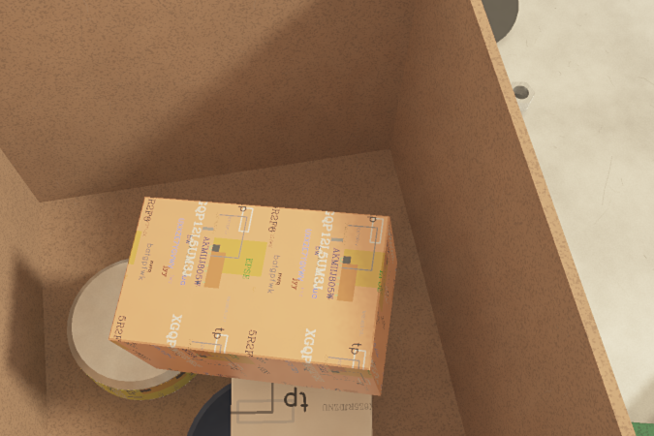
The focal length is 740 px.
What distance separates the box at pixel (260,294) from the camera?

33.6 centimeters

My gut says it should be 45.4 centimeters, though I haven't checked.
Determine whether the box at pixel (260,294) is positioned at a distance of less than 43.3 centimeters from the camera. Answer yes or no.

Yes

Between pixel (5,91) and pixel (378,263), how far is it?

23.2 centimeters

